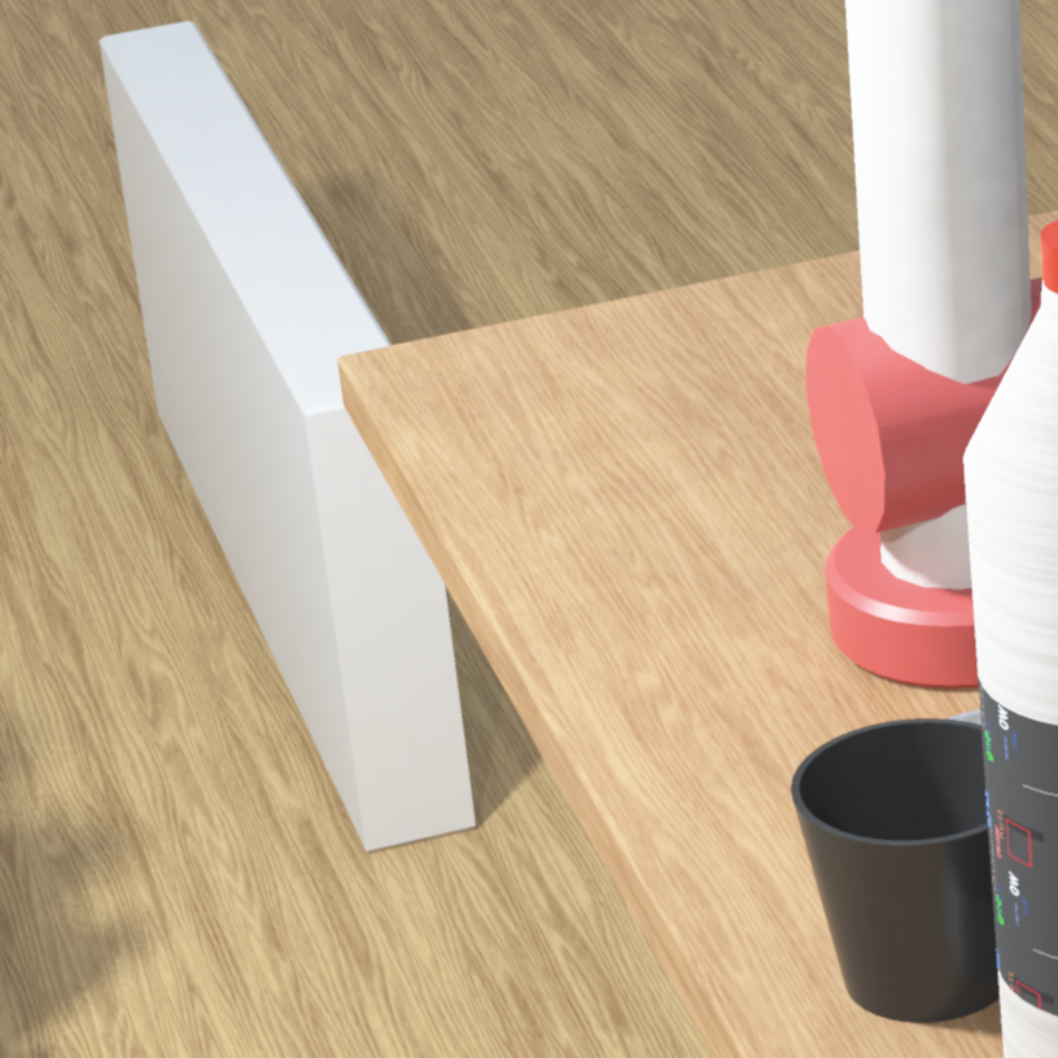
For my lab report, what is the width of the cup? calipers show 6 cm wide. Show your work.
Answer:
Physical span ≈ 6.0 cm (your figure)
Answer: 6.0 cm
